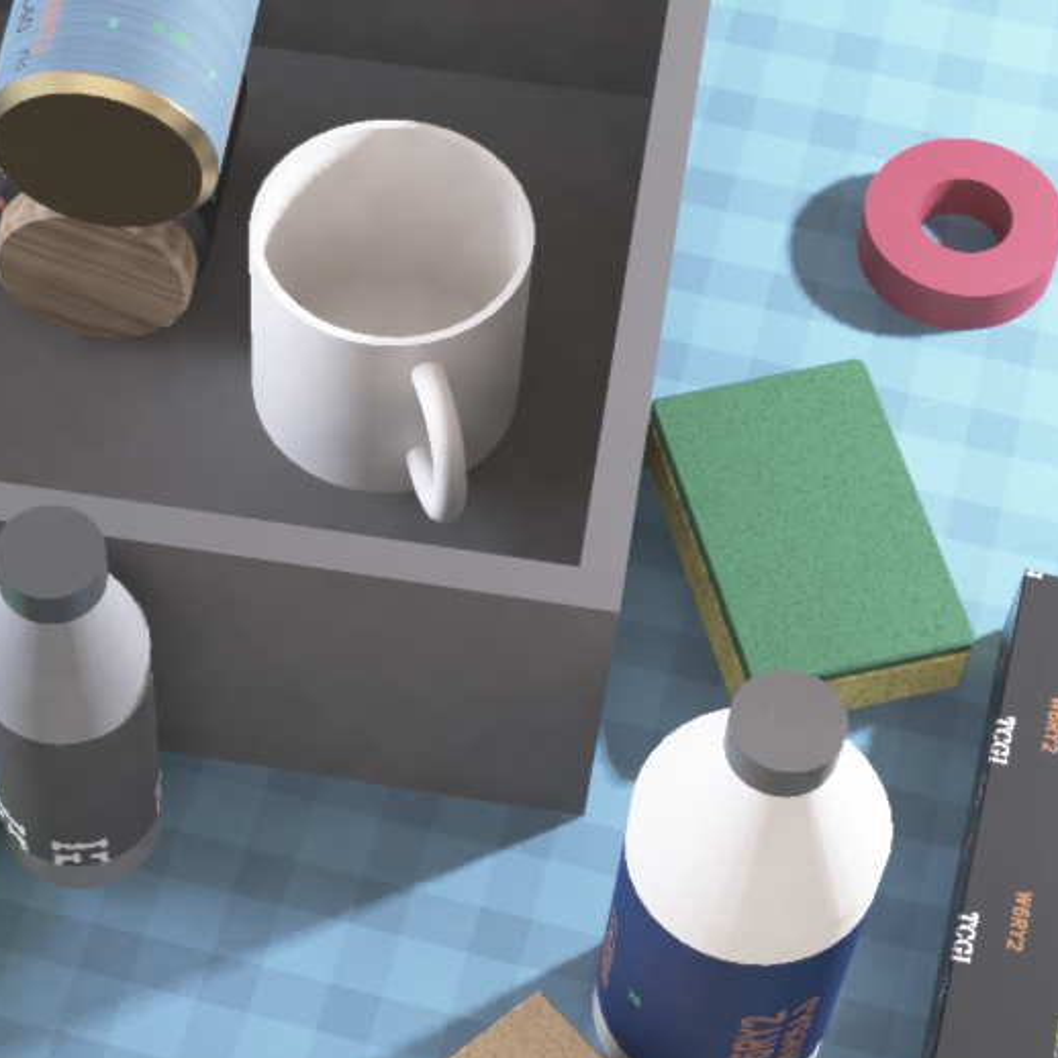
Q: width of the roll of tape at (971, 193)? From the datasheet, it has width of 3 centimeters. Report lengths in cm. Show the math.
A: Real span = 3.0 cm (from the question)
Answer: 3.0 cm
